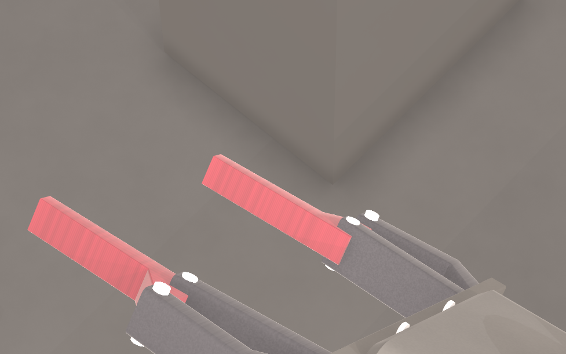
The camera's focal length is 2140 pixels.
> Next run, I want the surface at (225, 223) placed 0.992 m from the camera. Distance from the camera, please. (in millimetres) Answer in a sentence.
Measured from the camera, the surface at (225, 223) is 1828 mm away.
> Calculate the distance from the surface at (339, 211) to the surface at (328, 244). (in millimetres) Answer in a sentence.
Between the surface at (339, 211) and the surface at (328, 244), the distance is 1169 mm.
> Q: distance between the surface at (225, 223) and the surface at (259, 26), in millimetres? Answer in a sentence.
The straight-line distance between the surface at (225, 223) and the surface at (259, 26) is 197 mm.
